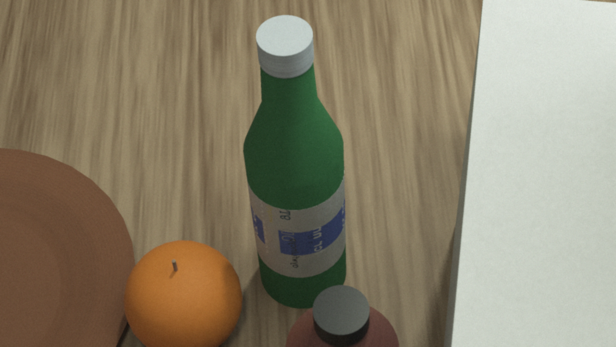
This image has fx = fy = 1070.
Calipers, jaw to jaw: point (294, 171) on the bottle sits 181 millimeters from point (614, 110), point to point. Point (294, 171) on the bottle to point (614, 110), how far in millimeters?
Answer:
181 millimeters
